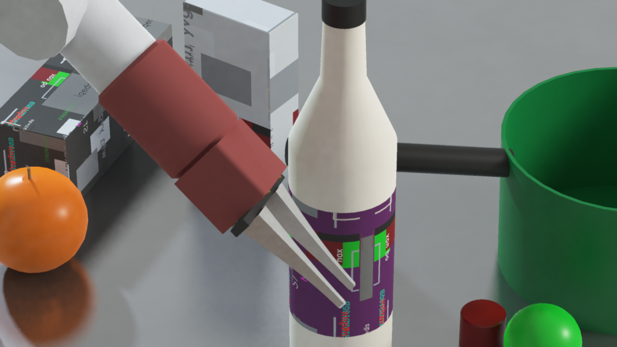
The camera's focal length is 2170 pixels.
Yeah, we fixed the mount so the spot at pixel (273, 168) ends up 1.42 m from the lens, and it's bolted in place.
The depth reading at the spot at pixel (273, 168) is 1.42 m.
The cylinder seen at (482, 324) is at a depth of 1.59 m.
